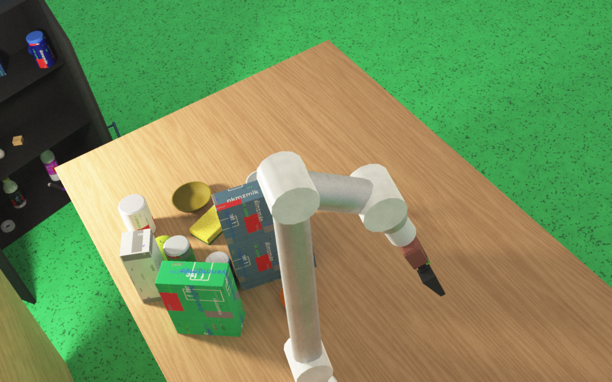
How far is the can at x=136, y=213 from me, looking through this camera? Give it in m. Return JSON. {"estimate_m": 1.98}
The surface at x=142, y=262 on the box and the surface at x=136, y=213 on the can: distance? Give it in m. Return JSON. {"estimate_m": 0.22}
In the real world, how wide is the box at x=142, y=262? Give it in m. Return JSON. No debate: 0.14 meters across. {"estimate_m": 0.14}
